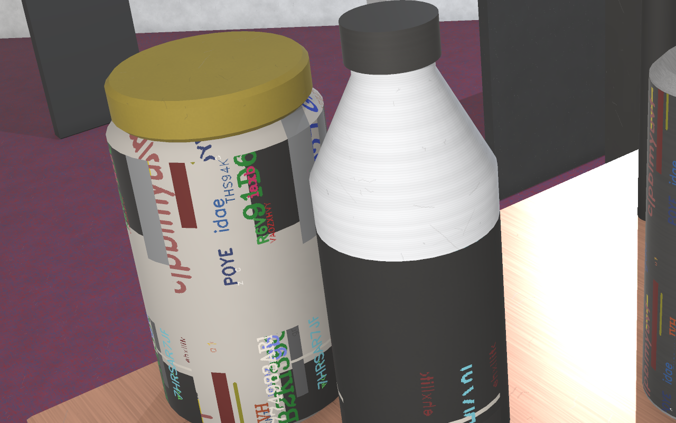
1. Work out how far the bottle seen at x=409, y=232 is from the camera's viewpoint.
I'd say 32.4 centimetres.
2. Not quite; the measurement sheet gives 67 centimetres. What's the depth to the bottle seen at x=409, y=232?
The stated value is 67 centimetres.
